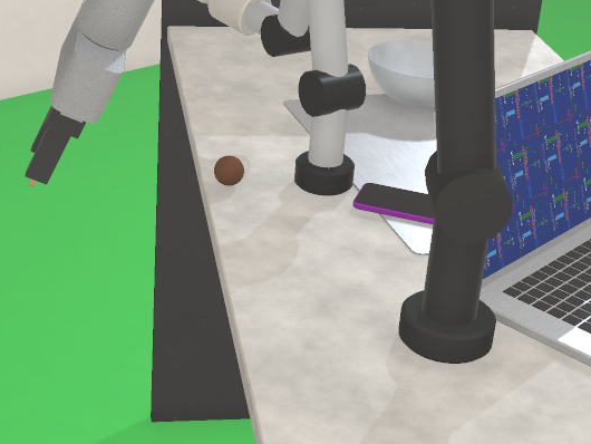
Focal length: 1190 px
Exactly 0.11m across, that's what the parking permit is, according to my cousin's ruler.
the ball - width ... 0.04m
